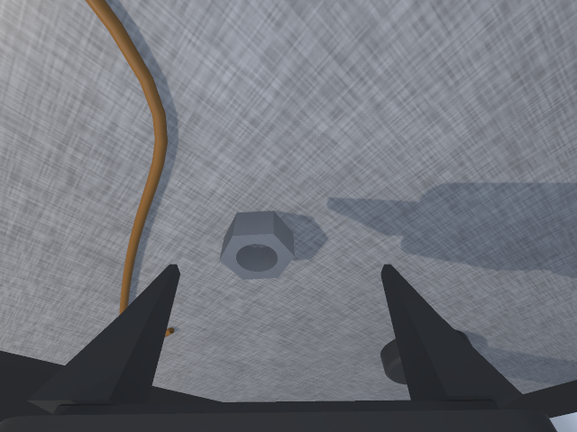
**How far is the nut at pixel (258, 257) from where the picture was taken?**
Its depth is about 179 mm.

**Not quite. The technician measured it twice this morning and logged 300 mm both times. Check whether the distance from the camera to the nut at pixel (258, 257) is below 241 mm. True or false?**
False.

